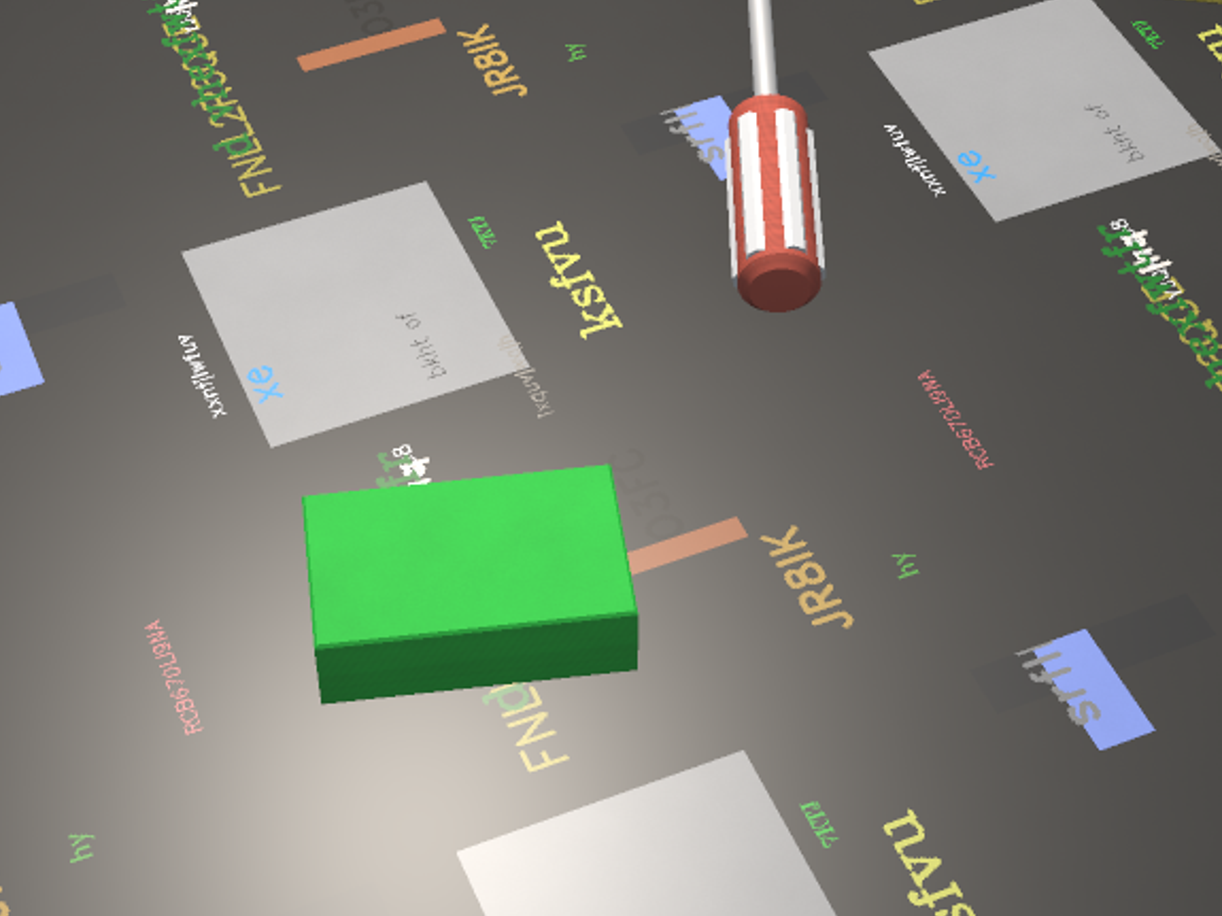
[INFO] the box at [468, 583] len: 3 inches
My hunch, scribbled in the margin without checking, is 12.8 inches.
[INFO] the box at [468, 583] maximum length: 3 inches
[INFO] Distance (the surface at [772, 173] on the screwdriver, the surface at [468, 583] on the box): 6.5 inches
